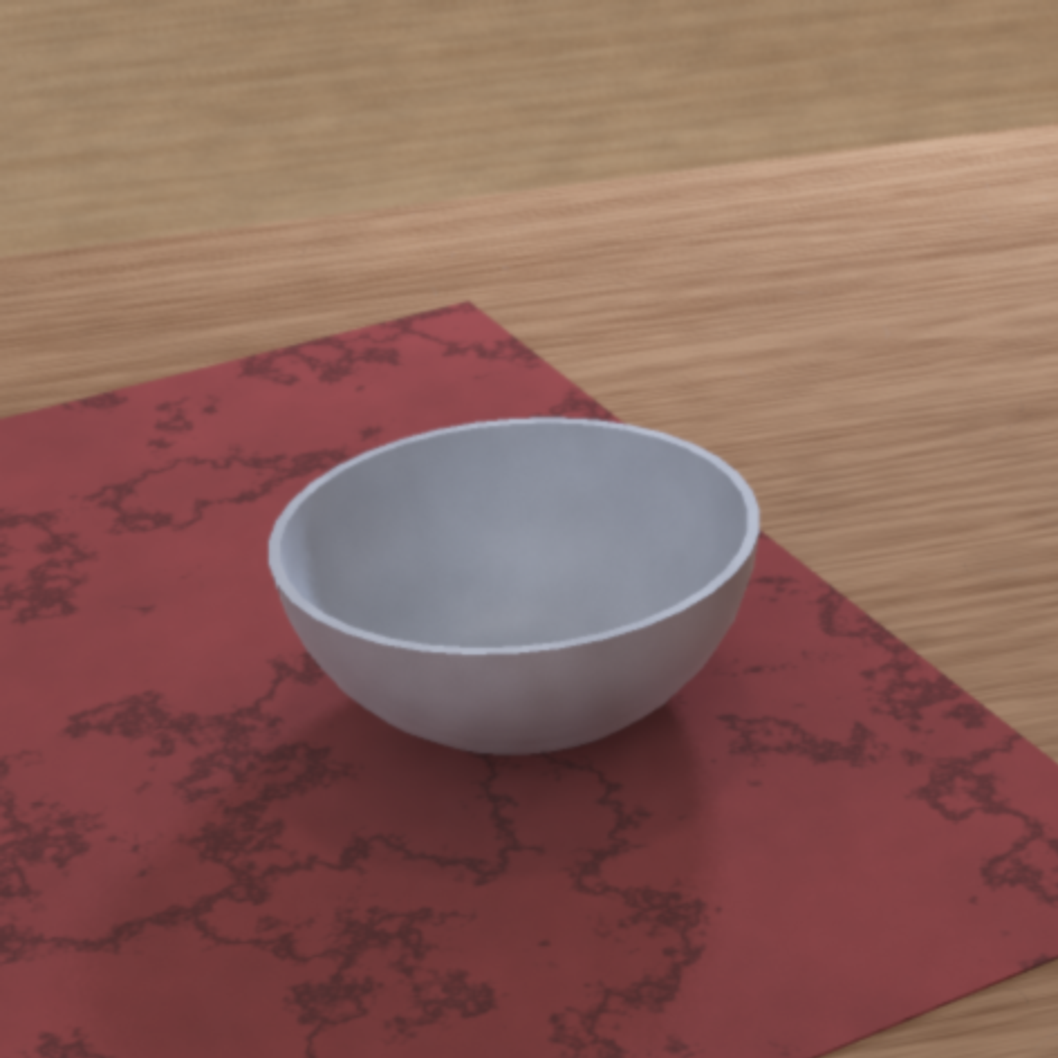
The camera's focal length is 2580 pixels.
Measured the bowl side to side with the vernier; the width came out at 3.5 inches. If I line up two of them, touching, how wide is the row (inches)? 7 inches
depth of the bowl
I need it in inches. 21.6 inches
